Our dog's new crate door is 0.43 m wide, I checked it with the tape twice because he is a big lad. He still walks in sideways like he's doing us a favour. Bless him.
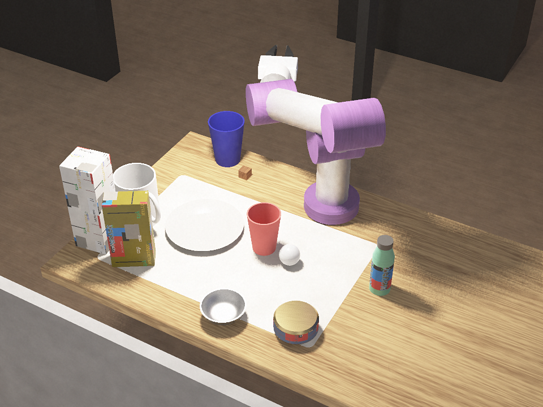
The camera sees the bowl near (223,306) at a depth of 1.62 m.
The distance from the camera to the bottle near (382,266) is 1.59 m.
